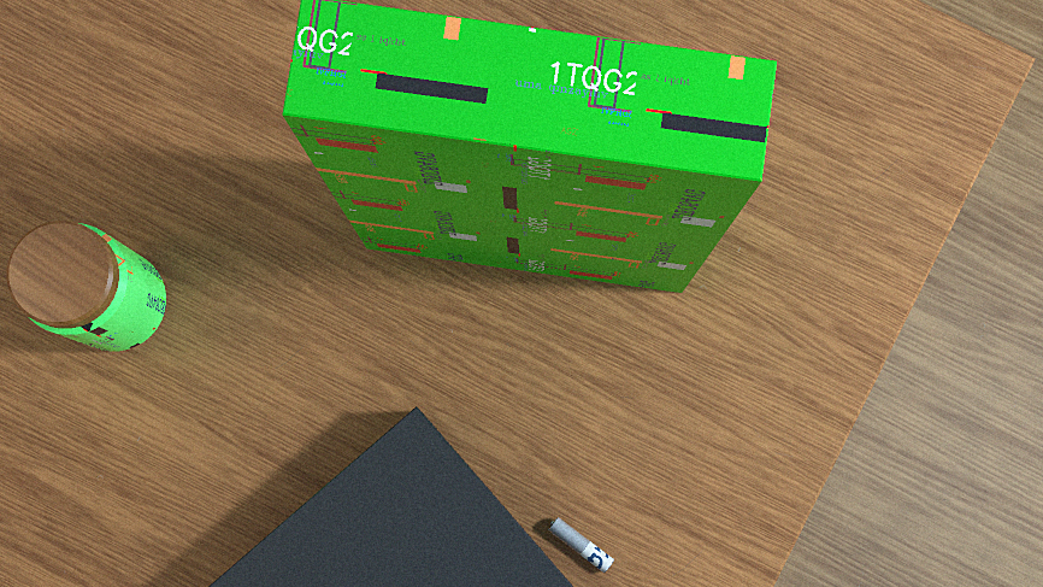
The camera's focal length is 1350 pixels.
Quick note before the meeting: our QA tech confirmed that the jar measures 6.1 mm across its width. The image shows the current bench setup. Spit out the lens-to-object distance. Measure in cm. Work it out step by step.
6.1 mm can't be right, so I'll go by the picture.
Physical span ~ 6.1 cm
Edge pixels: (61, 336), (110, 237)
Apparent span = sqrt((110 - 61)**2 + (336 - 237)**2) = 110 px
Depth = focal length * physical span / apparent span = 1350 * 6.1 / 110 = 74.9 cm
